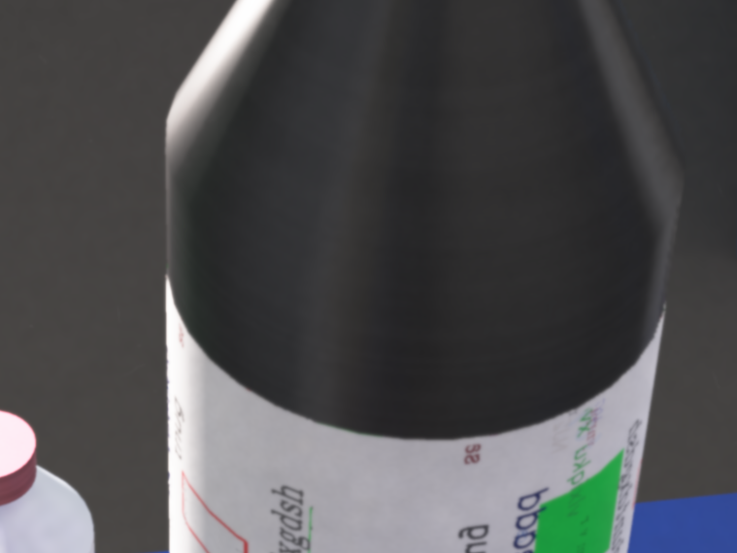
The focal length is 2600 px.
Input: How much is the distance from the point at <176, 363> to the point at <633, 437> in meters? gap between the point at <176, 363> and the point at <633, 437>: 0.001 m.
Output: 0.001 m can't be right. It looks like about 0.064 m.
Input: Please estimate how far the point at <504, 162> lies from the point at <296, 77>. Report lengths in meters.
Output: Roughly 0.027 m
